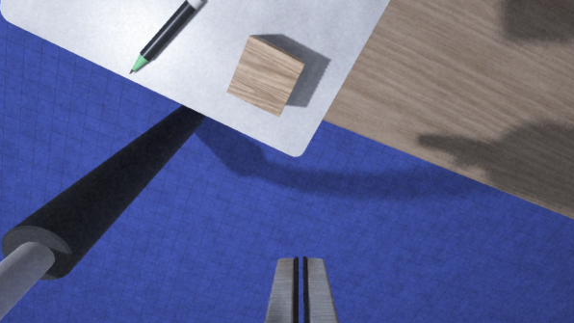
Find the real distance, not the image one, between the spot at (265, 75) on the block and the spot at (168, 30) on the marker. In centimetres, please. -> 11.4cm.
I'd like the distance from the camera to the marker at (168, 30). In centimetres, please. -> 31cm.
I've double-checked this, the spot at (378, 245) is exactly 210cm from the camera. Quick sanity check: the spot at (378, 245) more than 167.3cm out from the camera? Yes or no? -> Yes.
